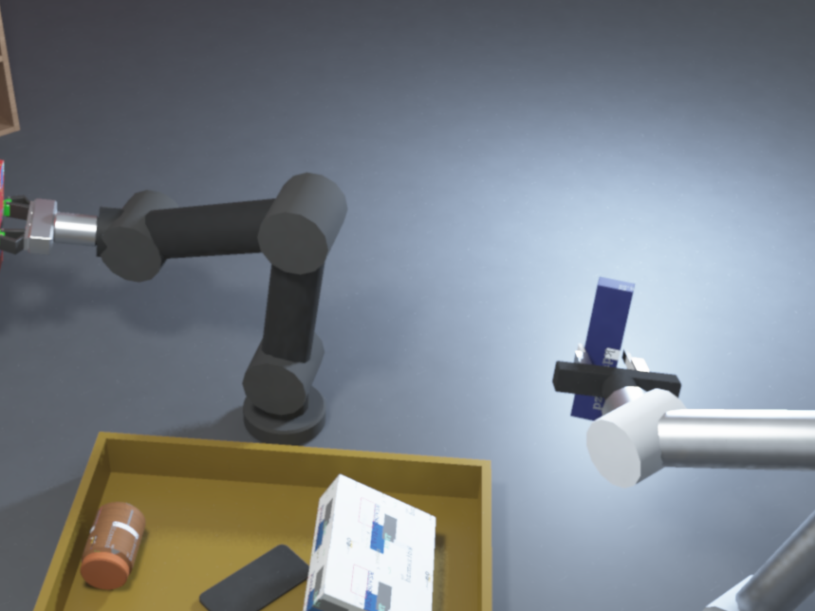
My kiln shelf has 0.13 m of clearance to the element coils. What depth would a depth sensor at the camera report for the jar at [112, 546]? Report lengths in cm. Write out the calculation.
Real span ≈ 12.1 cm
Opposite edges: (98, 587), (126, 504)
Apparent span = √((126 − 98)² + (587 − 504)²) = 88 px
Focal length ≈ 1200 px
Depth = focal length × real span ÷ apparent span = 1200 × 12.1 ÷ 88 = 165.0 cm
